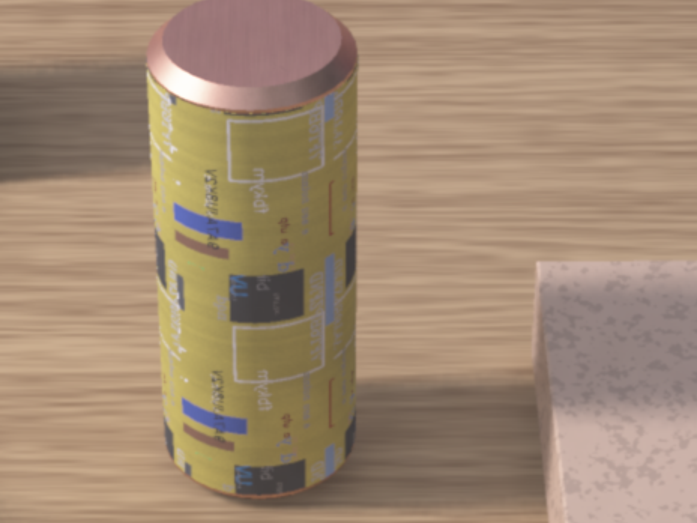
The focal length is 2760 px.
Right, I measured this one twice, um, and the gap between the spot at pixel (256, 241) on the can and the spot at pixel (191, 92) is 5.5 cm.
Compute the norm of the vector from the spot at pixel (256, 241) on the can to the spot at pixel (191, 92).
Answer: 5.5 cm.
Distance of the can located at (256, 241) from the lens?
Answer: 87 cm.
